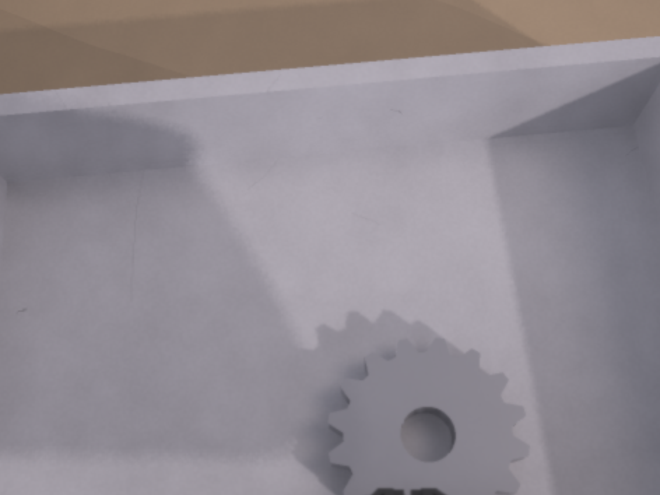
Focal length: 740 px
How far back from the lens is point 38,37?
20.6 centimetres from the camera.

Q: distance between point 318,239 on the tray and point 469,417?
I'd say 5.5 centimetres.

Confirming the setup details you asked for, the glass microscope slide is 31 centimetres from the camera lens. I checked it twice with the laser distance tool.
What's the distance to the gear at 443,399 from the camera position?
I'd estimate 15.2 centimetres.

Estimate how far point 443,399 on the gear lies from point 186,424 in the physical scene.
That's roughly 5.6 centimetres.

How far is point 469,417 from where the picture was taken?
15 centimetres, roughly.

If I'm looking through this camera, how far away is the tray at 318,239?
Roughly 17.5 centimetres from the viewpoint.

